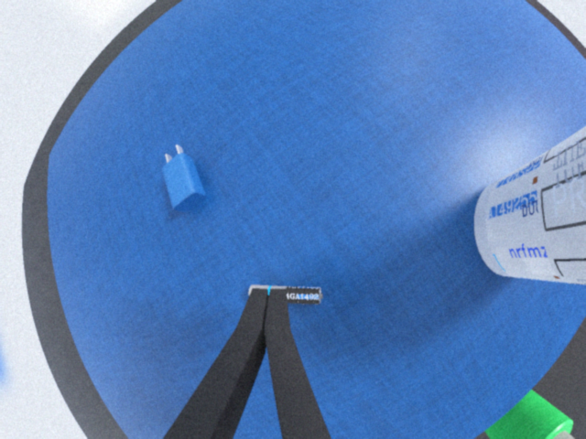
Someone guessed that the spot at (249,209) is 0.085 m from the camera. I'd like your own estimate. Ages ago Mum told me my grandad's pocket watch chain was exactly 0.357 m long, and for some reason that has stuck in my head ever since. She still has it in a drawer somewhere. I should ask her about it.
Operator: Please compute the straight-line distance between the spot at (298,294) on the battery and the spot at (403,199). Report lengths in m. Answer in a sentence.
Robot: Taking depth into account, the spot at (298,294) on the battery and the spot at (403,199) are 0.087 m apart.
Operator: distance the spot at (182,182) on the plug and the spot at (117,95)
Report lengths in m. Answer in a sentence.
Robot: The distance from the spot at (182,182) on the plug to the spot at (117,95) is 0.254 m.
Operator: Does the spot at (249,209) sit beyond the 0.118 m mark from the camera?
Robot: Yes
